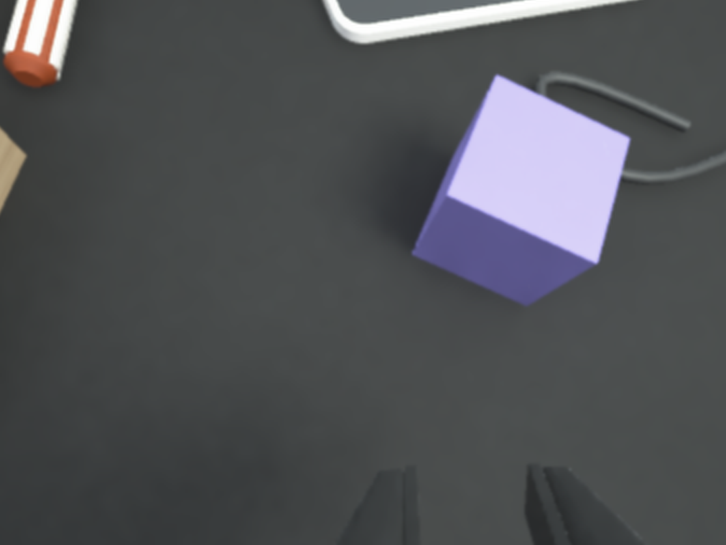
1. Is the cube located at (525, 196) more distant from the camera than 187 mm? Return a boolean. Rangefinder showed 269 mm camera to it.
True
